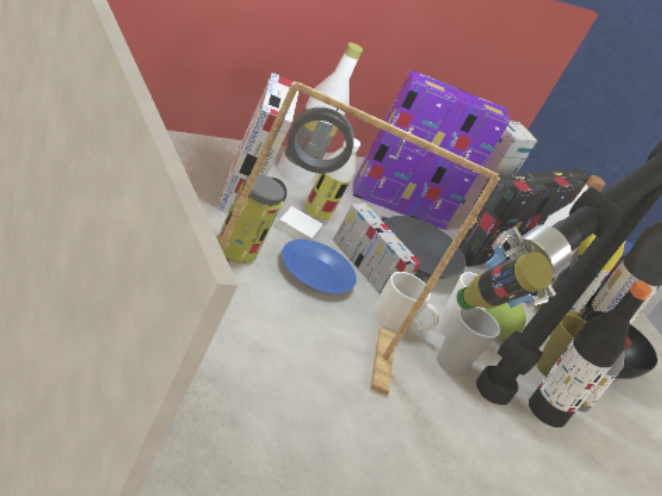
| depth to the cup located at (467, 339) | 69.4 in |
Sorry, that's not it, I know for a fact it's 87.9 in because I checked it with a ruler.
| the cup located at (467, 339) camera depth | 87.9 in |
